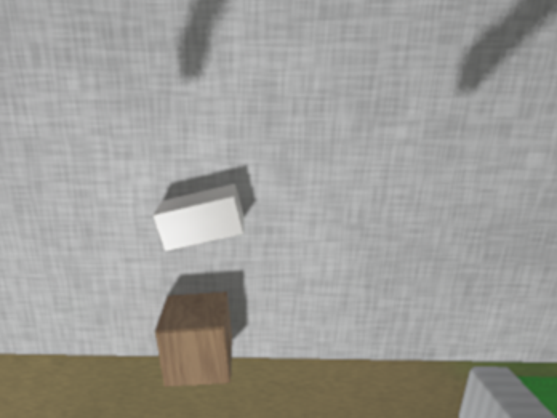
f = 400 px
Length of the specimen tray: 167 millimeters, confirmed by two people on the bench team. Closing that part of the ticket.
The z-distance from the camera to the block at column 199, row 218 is 187 millimeters.
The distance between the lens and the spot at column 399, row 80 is 195 millimeters.
